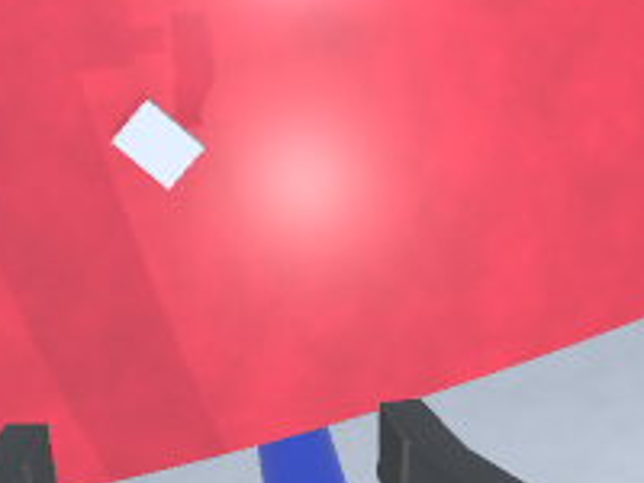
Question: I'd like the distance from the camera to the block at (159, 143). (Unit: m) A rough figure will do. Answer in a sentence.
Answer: I'd estimate 0.37 m.

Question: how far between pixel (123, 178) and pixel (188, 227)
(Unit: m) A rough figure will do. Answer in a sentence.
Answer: It's about 0.05 m.

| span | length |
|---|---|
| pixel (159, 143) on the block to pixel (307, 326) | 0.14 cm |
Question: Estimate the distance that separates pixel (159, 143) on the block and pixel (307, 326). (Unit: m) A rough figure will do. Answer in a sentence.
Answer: That 0.14 cm doesn't fit this picture. I'd estimate 0.14 m.

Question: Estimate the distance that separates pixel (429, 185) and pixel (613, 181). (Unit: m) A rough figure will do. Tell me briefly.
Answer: Approximately 0.13 m.

